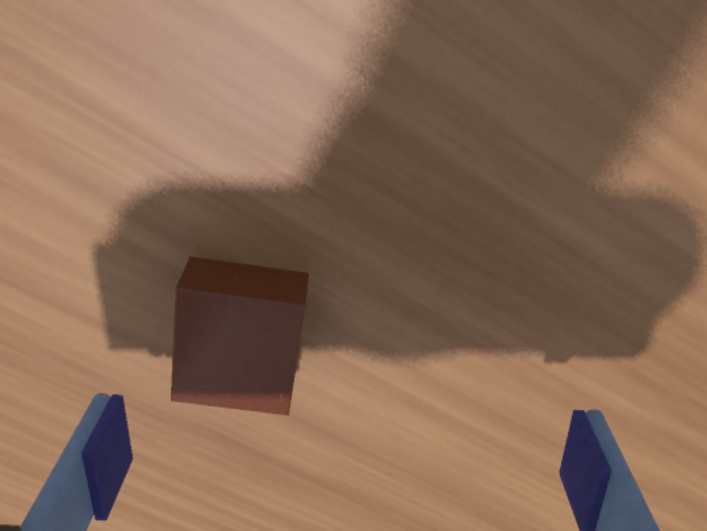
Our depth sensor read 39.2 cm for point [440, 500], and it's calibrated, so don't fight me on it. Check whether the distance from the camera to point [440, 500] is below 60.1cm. Yes
